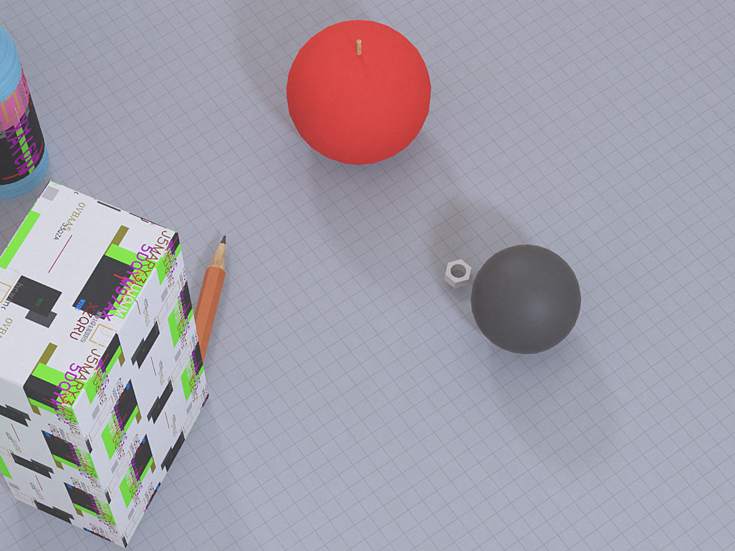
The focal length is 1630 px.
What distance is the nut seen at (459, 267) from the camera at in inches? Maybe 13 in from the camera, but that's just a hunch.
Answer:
34.6
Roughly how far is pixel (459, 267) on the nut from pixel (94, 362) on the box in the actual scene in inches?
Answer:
10.7
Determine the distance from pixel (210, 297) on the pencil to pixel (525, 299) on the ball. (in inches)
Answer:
6.7
